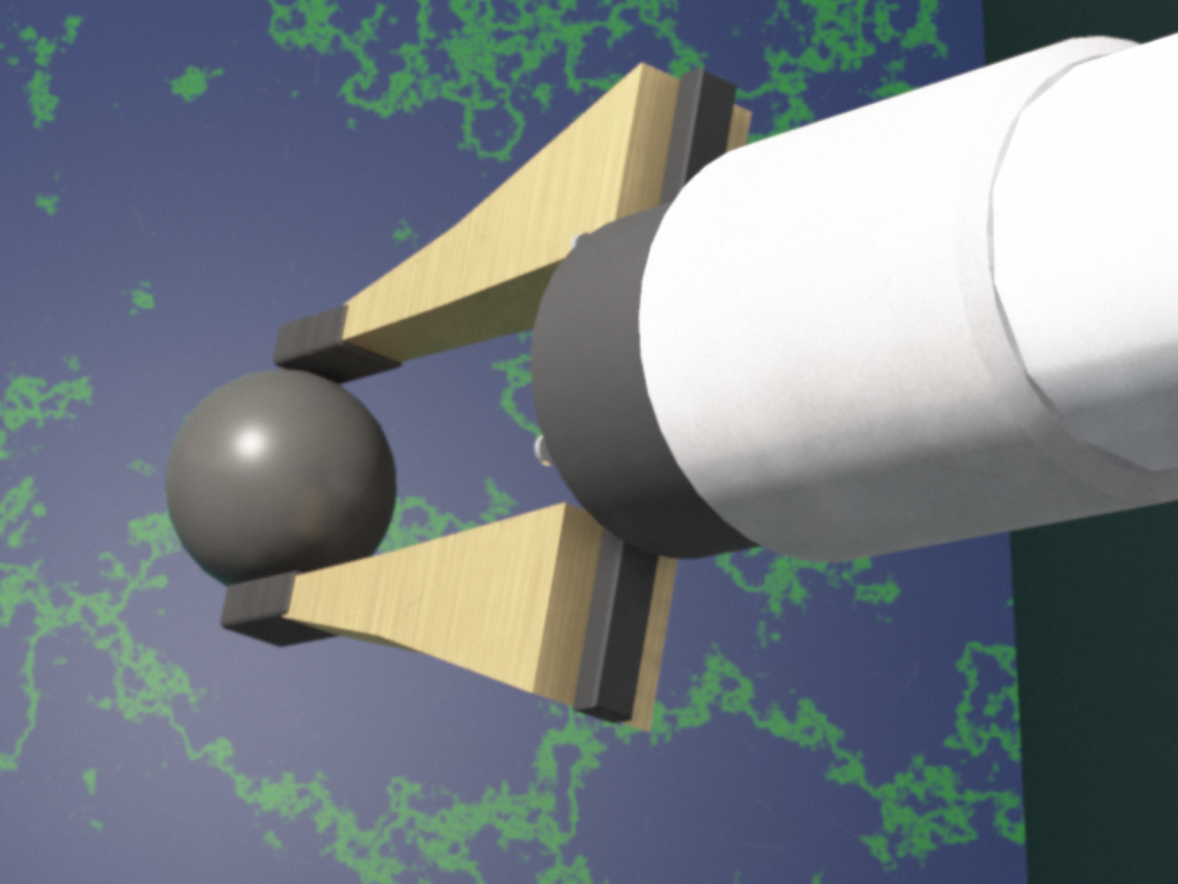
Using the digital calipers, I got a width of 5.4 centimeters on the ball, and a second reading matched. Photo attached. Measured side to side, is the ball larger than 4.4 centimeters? Yes
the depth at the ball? 89 centimeters
